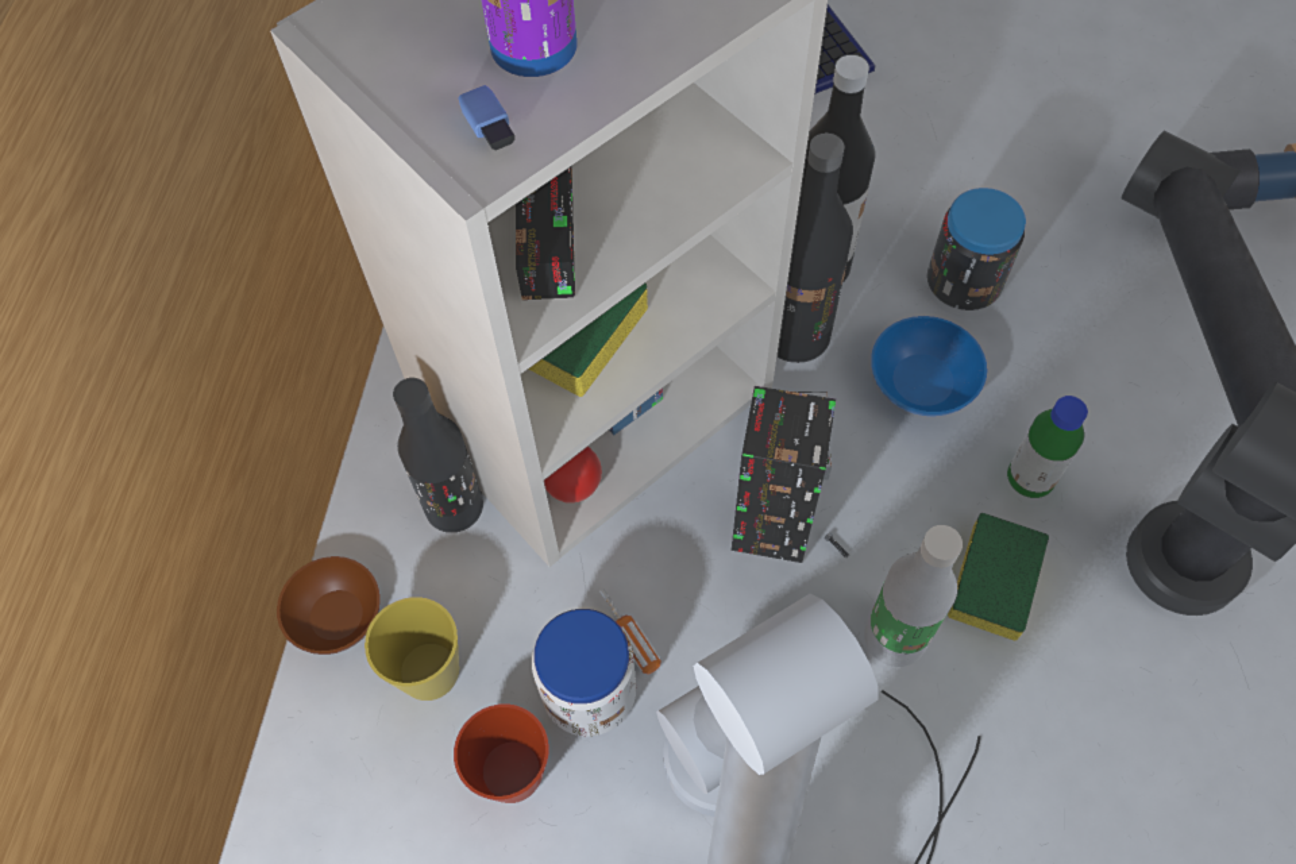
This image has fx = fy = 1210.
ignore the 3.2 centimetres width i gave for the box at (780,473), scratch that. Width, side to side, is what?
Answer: 7.1 centimetres
